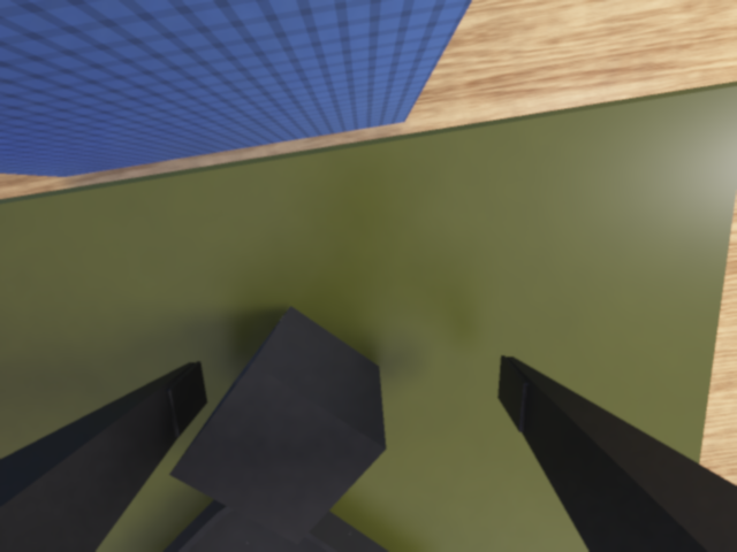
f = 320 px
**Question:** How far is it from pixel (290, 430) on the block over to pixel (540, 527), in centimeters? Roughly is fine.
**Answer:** around 15cm

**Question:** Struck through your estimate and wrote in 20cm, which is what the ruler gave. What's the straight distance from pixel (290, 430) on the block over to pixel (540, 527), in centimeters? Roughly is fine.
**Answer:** 20cm

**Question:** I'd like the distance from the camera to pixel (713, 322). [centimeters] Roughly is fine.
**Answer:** around 17cm

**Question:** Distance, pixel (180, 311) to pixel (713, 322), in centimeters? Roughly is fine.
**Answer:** around 29cm

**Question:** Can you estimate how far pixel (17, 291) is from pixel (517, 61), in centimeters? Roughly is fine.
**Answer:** around 151cm

